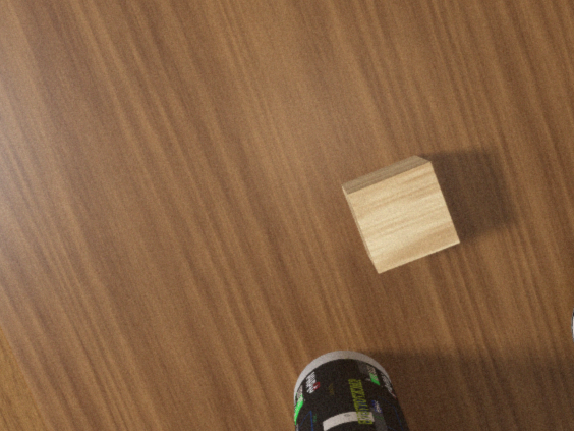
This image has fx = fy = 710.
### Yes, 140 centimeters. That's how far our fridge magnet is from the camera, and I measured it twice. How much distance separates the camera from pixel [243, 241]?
About 45.6 centimeters

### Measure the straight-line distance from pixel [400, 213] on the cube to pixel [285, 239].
About 8.5 centimeters

